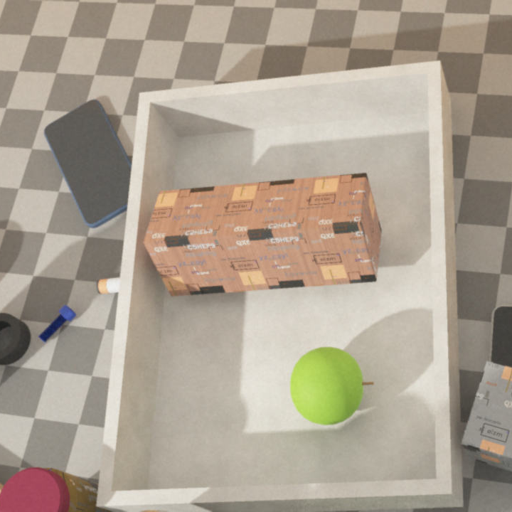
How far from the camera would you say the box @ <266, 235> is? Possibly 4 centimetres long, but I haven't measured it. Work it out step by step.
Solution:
Real size: about 21.4 cm
Opposite edges: (144, 243), (380, 226)
Size in pixels = sqrt((380 - 144)^2 + (243 - 226)^2) = 237 px
Focal length: about 990 px
Depth = focal length * real size / size in pixels = 990 * 21.4 / 237 = 89.4 cm
